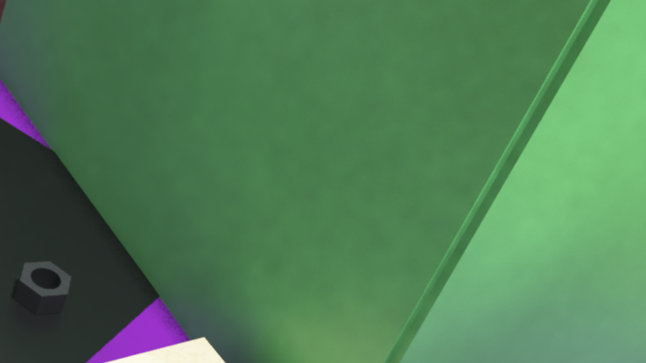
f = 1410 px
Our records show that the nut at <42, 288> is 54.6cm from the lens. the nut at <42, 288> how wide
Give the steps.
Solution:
Depth = 54.6 cm (your figure)
Edge pixels: (18, 281), (66, 294)
Size in pixels = sqrt((66 - 18)**2 + (294 - 281)**2) = 50 px
Real size = depth * size in pixels / focal length = 54.6 * 50 / 1410 = 1.9 cm
